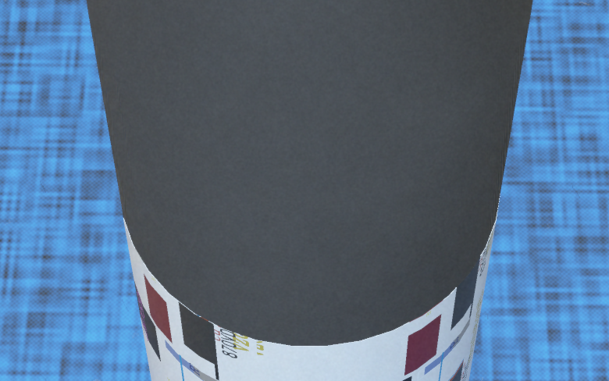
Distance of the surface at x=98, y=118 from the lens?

Roughly 0.62 m from the viewpoint.

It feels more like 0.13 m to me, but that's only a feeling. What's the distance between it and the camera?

0.62 m, roughly.

